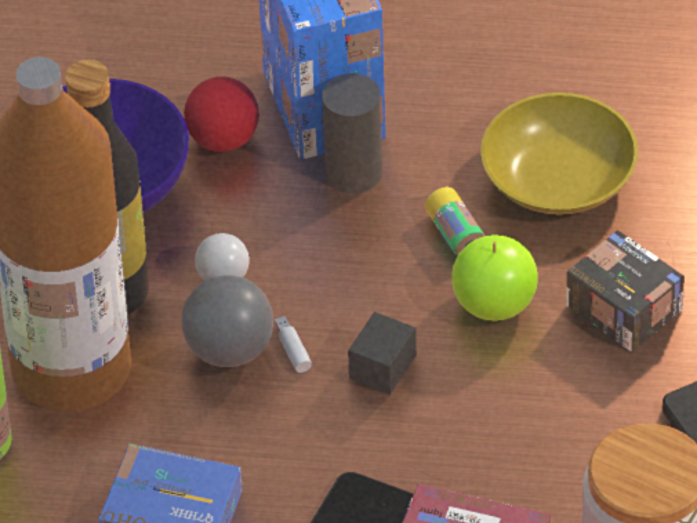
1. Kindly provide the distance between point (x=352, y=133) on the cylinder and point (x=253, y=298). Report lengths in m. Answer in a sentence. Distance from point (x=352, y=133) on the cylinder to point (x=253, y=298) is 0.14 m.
I get 0.14 m.
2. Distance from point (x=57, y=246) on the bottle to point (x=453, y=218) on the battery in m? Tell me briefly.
0.29 m
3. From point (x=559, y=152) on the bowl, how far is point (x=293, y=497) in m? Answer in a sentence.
I get 0.31 m.
